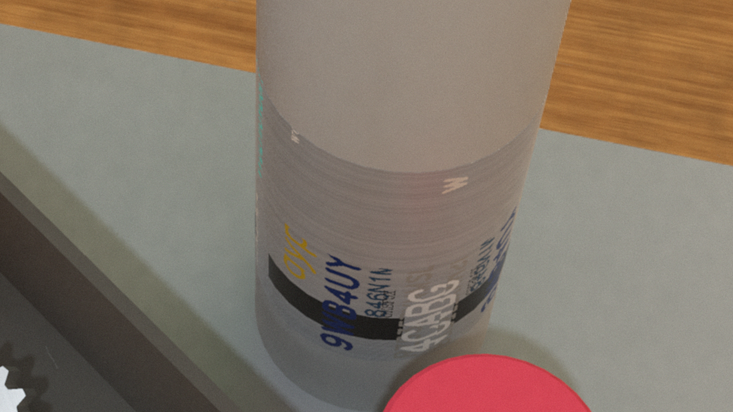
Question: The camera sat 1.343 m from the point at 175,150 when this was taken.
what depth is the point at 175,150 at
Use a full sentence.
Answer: The distance from the camera to the point at 175,150 is 1.343 m.

